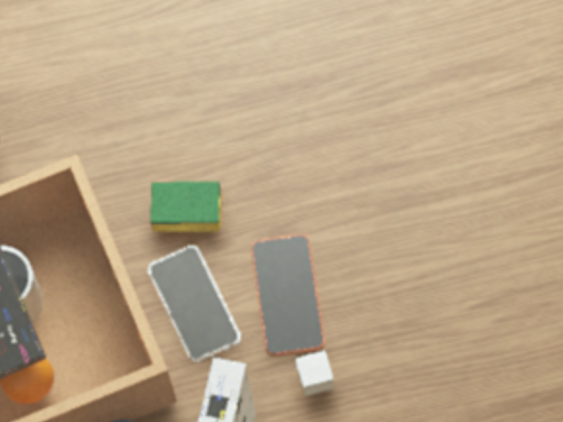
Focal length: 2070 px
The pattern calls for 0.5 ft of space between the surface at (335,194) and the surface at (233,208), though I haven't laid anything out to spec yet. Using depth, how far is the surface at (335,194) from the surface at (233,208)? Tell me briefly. It comes to 0.4 ft.
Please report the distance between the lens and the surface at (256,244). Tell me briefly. It's roughly 8.4 ft from the lens.
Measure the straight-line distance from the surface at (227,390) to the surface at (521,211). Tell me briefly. About 1.6 ft apart.
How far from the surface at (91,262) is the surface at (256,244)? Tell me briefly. Somewhere around 0.7 ft.
